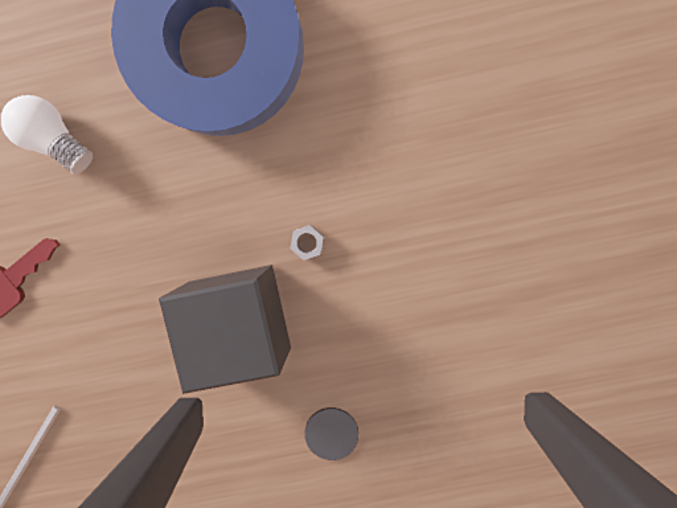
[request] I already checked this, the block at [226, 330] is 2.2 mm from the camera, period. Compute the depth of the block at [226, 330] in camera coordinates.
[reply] I think there's been a mix-up: it looks like 194 mm, not 2.2 mm.
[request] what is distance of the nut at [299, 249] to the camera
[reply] About 222 mm.
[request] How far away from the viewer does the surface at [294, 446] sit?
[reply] About 239 mm.
